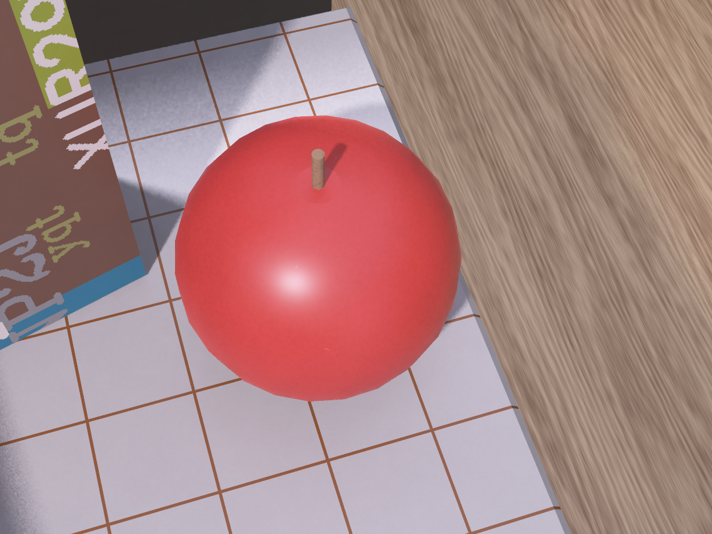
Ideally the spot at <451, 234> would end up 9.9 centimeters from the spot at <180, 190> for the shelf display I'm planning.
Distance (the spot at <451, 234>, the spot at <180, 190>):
8.7 centimeters.
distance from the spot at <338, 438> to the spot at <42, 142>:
9.4 centimeters.
